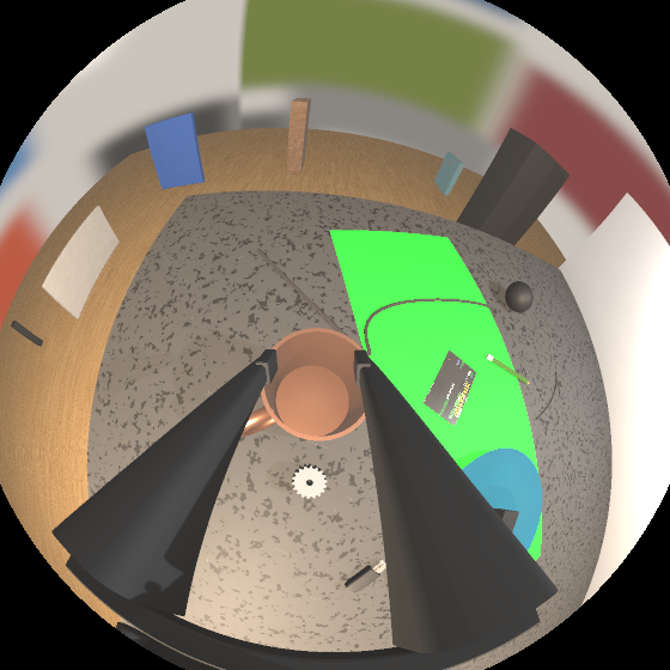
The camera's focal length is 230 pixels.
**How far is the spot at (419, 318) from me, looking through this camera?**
29.4 centimetres

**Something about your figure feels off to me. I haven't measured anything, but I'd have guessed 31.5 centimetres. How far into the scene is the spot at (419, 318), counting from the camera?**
29.4 centimetres

